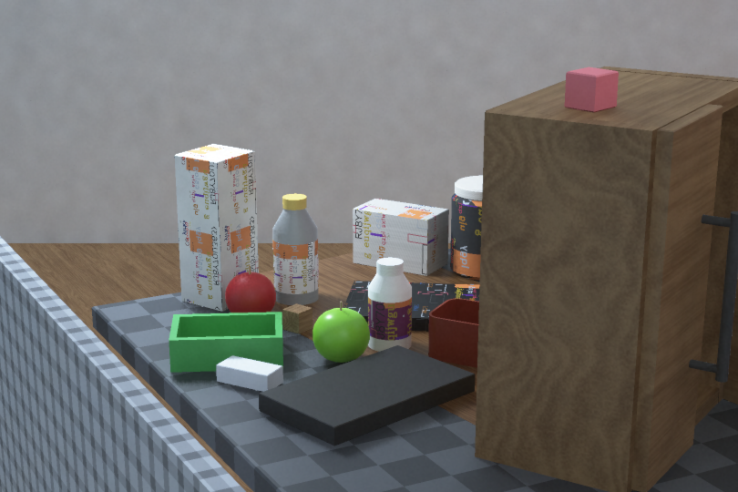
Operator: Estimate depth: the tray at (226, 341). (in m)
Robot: 1.54 meters
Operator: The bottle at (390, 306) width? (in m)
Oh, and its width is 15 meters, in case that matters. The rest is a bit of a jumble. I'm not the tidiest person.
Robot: It looks closer to 0.05 meters, so I'd double-check that 15 meters.
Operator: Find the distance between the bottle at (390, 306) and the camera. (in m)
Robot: 1.58 meters
